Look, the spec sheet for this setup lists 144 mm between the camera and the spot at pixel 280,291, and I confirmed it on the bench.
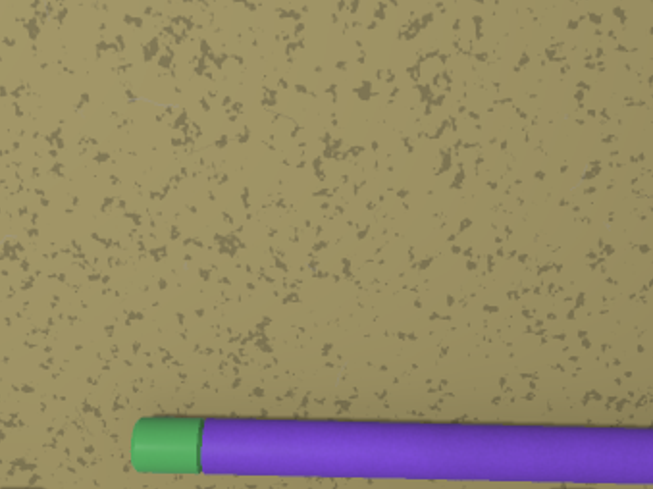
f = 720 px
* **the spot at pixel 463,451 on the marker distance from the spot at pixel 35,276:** 92 mm
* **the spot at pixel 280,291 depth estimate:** 144 mm
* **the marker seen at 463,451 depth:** 140 mm
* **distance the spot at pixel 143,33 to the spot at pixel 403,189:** 56 mm
